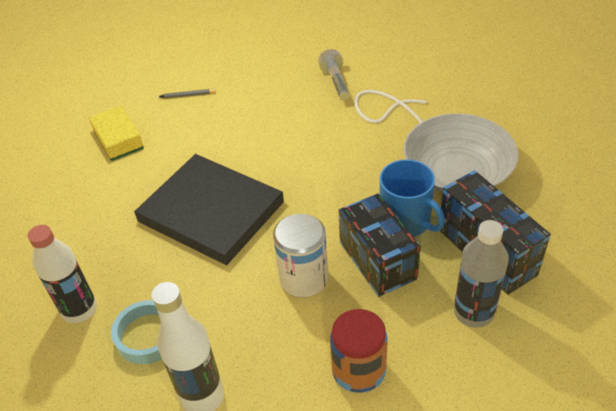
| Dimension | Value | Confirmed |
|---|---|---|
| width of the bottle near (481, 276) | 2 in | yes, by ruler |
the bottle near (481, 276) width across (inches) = 2
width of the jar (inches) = 2.4
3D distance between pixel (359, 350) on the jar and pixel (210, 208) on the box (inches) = 13.7
